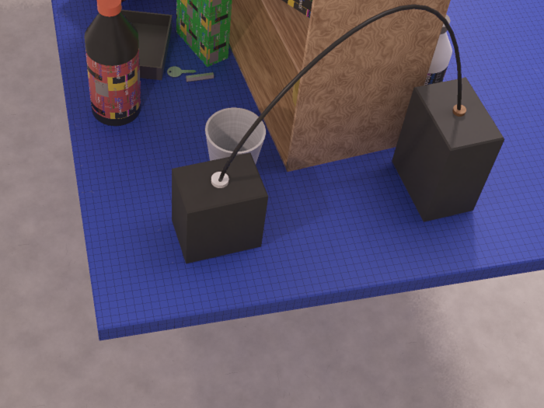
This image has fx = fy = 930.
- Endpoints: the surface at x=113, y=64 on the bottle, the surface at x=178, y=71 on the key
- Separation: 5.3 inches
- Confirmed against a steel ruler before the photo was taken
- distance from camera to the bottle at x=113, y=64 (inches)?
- The depth is 35.2 inches.
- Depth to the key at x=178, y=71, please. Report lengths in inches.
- Depth: 40.1 inches.
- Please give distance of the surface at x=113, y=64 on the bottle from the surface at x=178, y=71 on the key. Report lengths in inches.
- 5.3 inches
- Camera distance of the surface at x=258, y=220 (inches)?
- It's 33.6 inches away.
